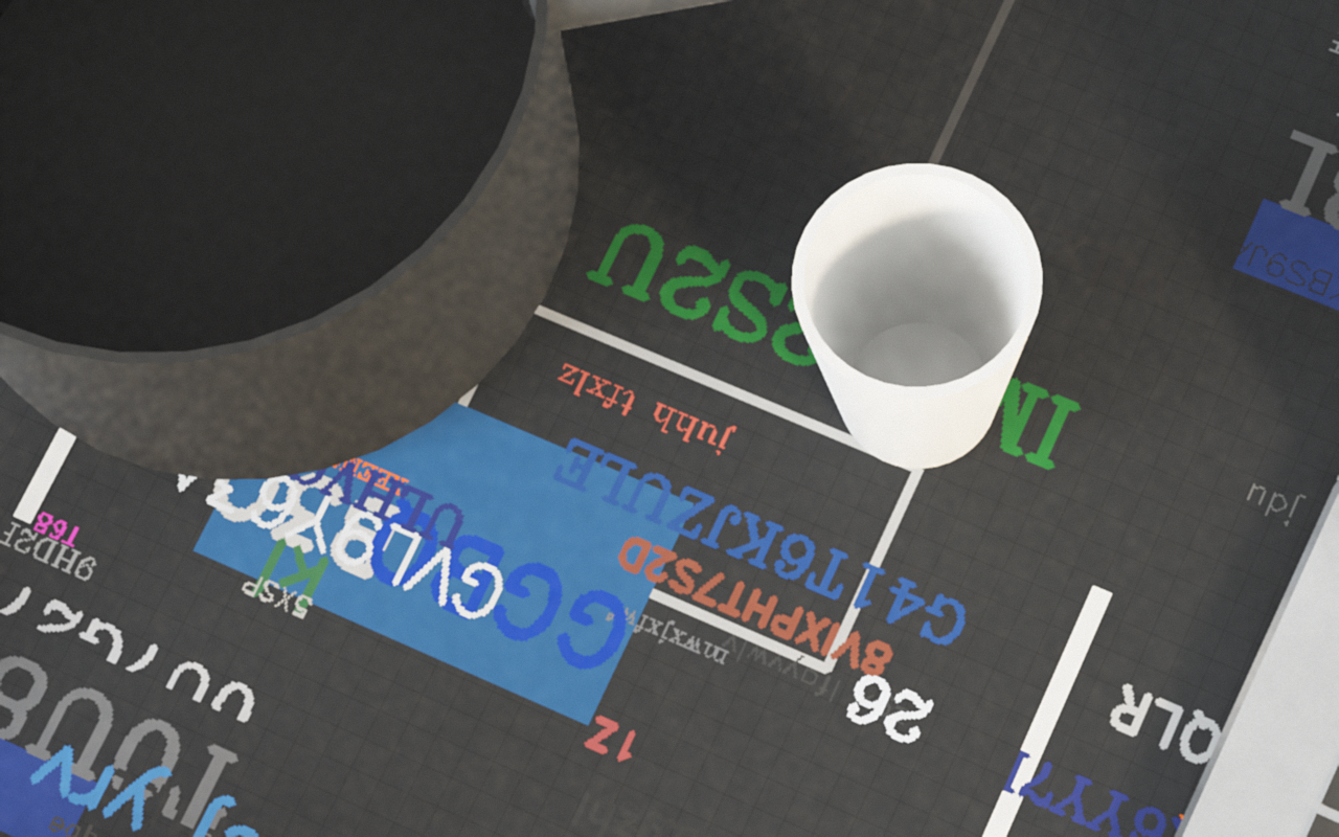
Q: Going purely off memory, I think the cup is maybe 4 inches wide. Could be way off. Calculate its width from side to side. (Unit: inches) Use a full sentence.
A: Edge to edge, the cup spans 2.5 inches.
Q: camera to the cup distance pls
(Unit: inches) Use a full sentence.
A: In camera coordinates, the cup has a depth of 38.6 inches.
